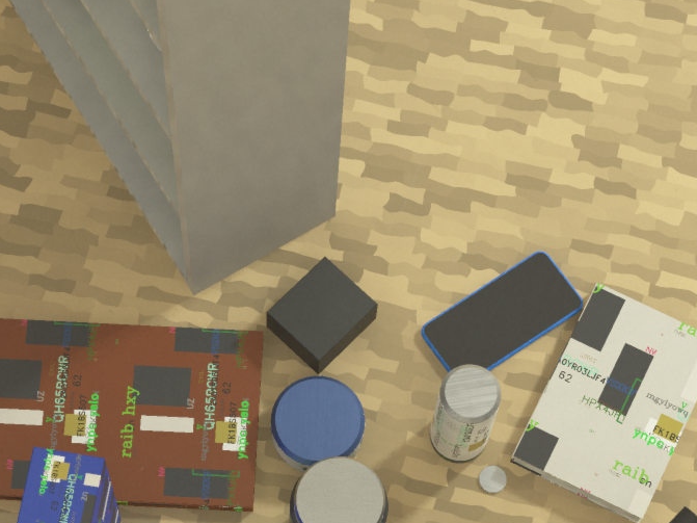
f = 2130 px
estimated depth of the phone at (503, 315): 6.5 ft
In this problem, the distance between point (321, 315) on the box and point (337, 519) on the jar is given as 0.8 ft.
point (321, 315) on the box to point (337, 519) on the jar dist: 0.8 ft
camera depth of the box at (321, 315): 6.5 ft
